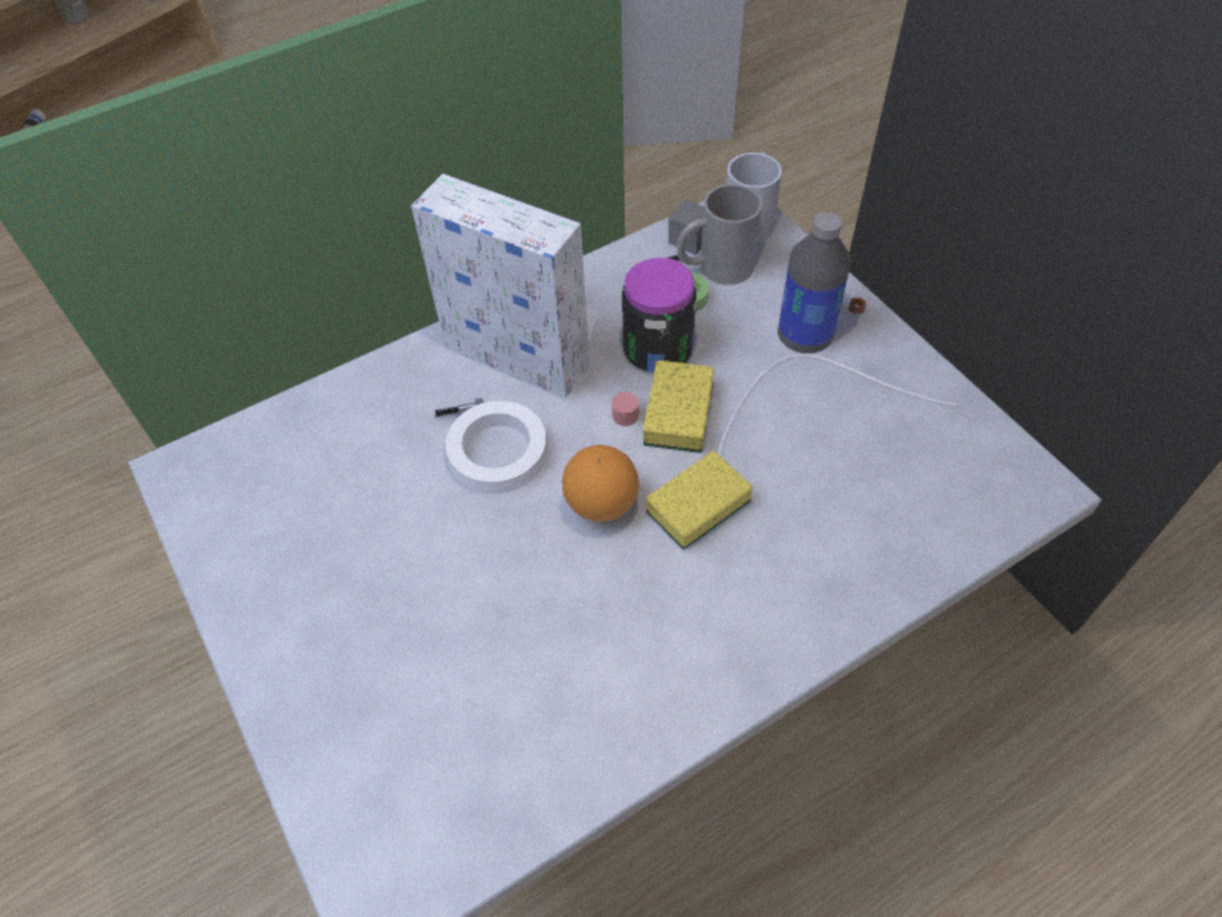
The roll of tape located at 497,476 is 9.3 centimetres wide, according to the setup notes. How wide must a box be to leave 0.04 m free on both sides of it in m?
0.173 m
